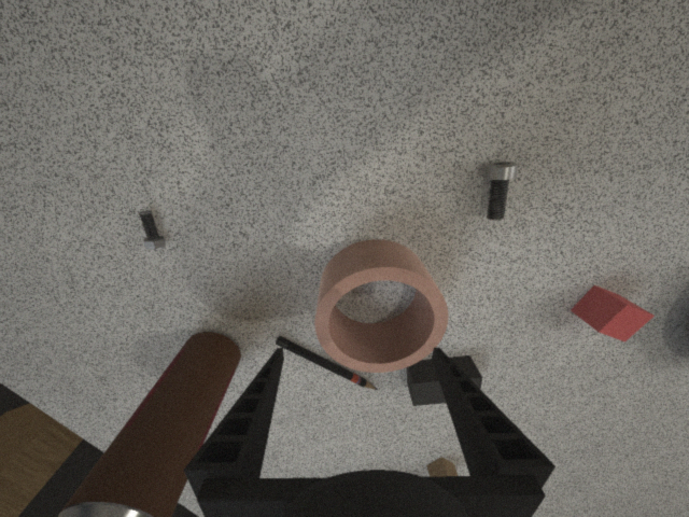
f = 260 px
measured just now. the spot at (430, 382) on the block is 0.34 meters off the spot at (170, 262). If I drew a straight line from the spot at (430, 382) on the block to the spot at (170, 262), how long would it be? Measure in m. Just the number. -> 0.34
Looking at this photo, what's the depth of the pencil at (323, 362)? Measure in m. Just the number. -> 0.346
